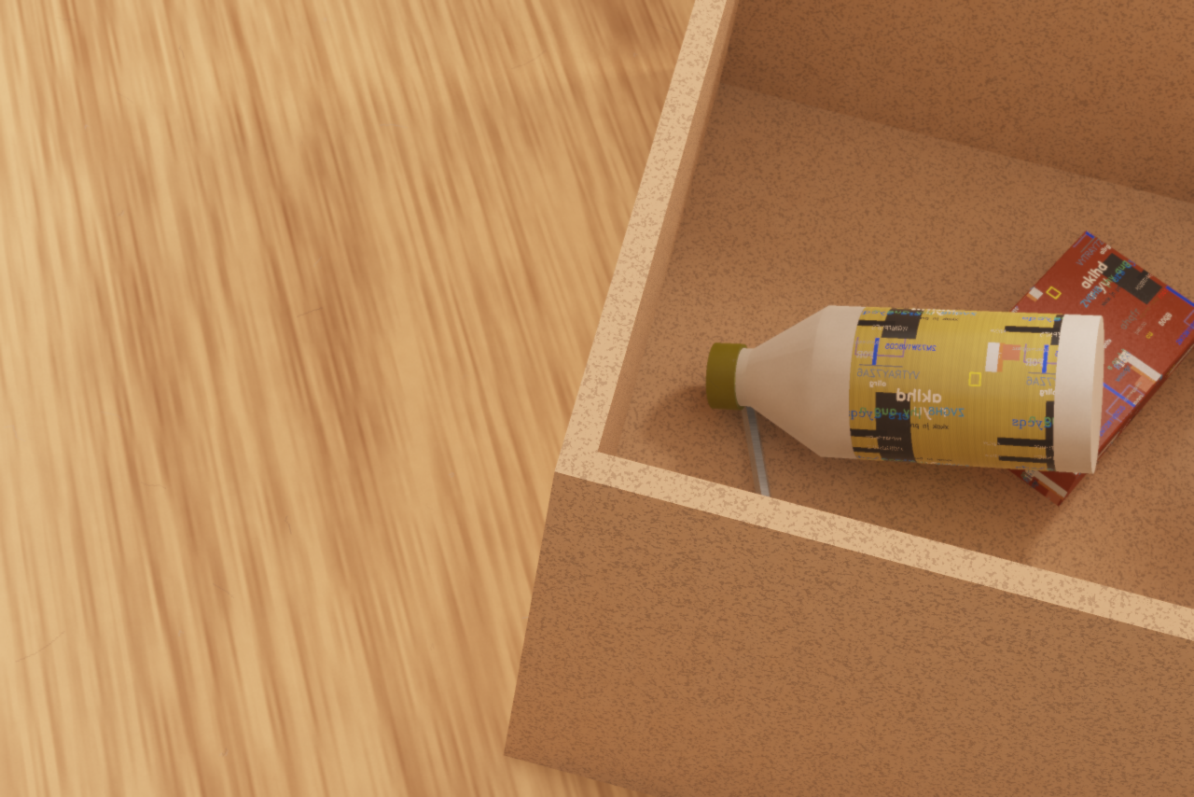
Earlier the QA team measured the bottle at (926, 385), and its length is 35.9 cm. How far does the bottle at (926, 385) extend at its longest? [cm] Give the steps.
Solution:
Actual size = 35.9 cm (your figure)
Answer: 35.9 cm
